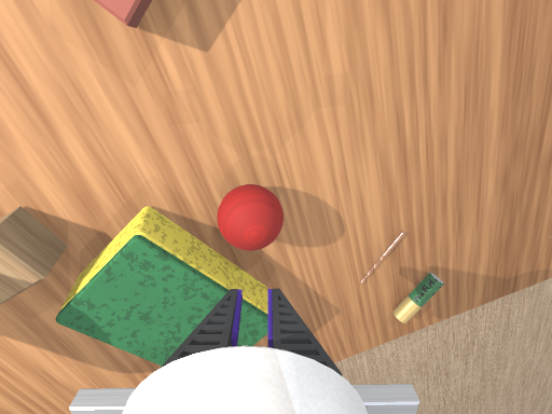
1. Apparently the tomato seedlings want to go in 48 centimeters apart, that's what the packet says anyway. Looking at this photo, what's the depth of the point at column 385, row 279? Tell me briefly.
It's 26.3 centimeters away.
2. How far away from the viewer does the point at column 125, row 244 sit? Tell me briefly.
Approximately 15.9 centimeters.
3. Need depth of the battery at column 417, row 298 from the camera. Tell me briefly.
It's 26.6 centimeters away.
